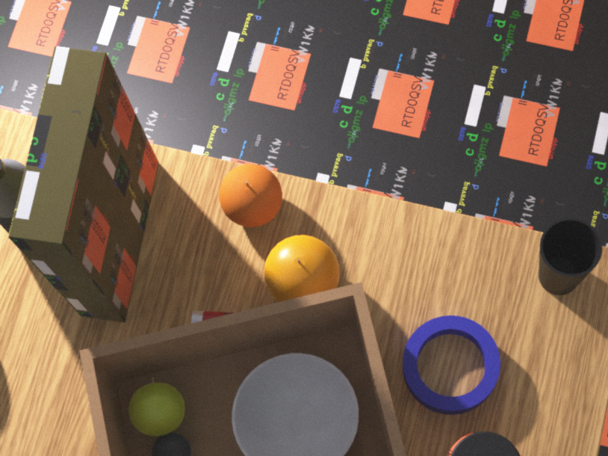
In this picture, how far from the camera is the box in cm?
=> 122 centimetres.
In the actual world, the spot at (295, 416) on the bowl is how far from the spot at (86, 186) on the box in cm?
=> 36 centimetres.
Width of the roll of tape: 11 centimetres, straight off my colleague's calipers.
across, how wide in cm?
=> 11 centimetres.
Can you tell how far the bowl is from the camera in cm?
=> 145 centimetres.
